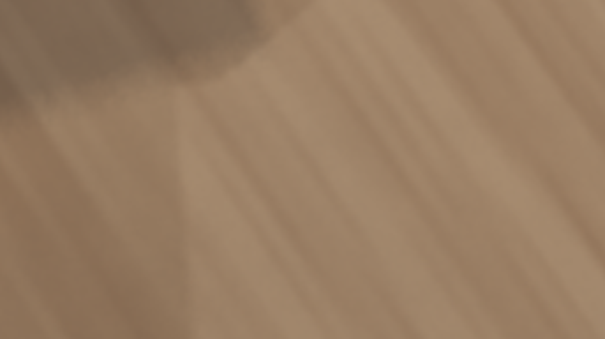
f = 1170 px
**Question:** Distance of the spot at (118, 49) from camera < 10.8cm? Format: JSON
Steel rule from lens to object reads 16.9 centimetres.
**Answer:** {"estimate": false}

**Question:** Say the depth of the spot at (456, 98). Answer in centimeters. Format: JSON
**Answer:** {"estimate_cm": 17.8}

